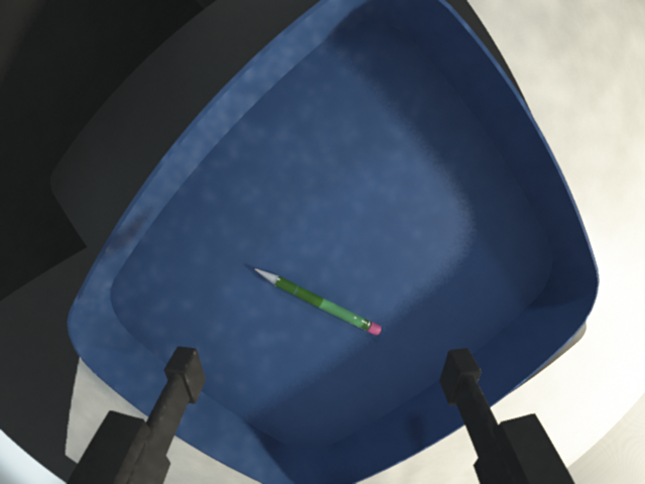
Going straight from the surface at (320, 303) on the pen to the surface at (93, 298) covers 16.9 centimetres.
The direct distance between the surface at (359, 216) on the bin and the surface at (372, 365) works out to 12.3 centimetres.
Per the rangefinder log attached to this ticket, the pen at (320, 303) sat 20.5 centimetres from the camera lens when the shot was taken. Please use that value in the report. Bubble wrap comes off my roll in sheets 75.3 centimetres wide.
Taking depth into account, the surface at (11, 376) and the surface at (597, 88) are 312.5 centimetres apart.
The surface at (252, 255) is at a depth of 20.1 centimetres.
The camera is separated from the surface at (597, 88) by 16.4 centimetres.
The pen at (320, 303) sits 20.5 centimetres from the camera.
